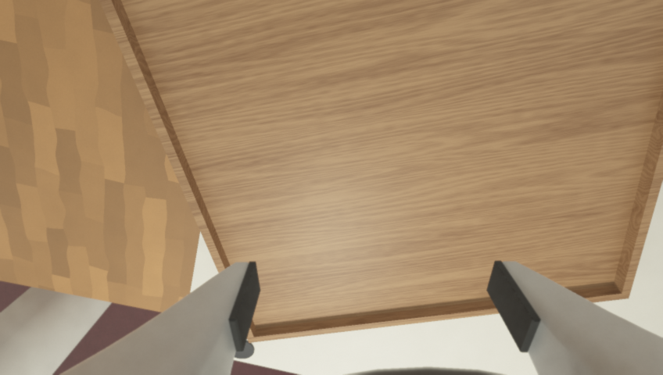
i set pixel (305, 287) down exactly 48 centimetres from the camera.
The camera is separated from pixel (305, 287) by 48 centimetres.
